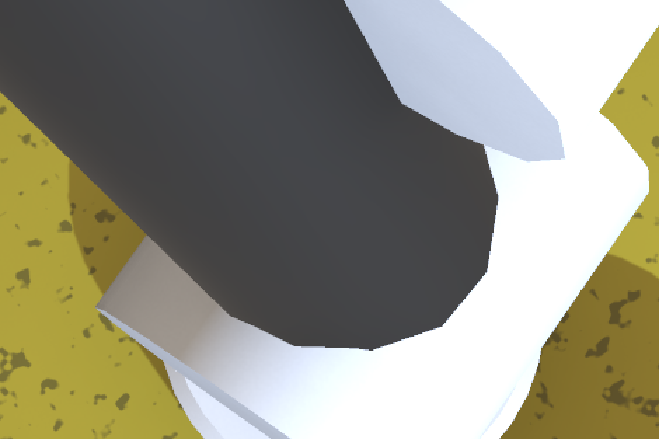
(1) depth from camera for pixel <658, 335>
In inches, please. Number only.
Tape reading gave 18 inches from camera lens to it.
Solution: 18
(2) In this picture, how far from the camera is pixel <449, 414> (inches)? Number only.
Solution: 12.3
